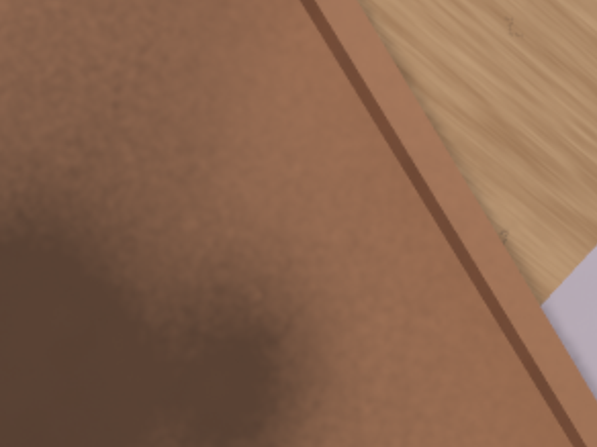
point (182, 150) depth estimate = 0.201 metres
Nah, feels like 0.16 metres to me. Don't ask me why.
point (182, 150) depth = 0.201 metres
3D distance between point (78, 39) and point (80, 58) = 0.003 metres
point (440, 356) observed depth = 0.221 metres
